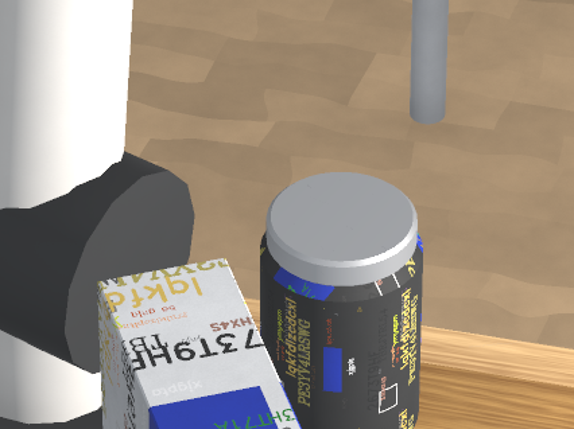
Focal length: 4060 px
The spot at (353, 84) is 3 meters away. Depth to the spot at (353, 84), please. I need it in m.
3
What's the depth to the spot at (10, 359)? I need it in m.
1.7
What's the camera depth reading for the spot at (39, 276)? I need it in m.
1.7
